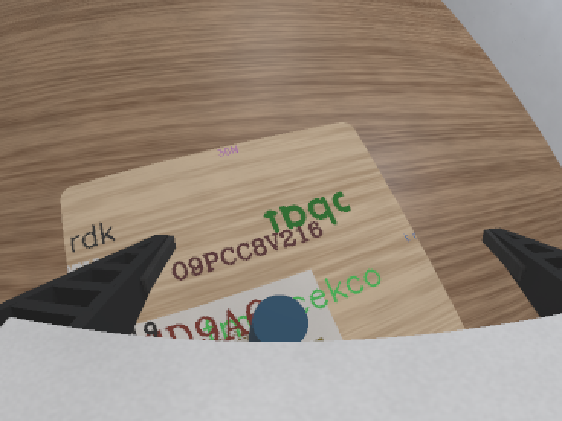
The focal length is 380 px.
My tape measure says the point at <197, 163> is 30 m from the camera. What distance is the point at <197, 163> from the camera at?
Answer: About 30.2 centimeters, going by the photo. Is 30 m a typo?
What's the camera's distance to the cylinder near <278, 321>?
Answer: About 19.7 centimeters
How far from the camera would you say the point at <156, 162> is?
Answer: About 29.8 centimeters
